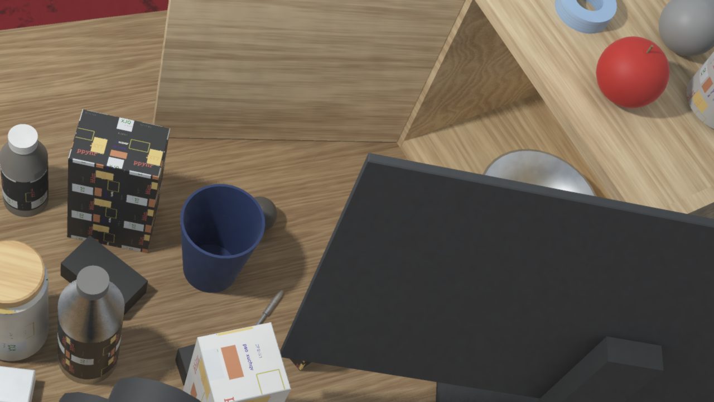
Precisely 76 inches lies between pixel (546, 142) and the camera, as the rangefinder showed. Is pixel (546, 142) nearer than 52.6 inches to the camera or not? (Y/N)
N.
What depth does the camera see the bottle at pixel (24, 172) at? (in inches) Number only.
60.9
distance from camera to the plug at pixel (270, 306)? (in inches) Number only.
65.4
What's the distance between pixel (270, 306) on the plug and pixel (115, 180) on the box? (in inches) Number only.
12.6
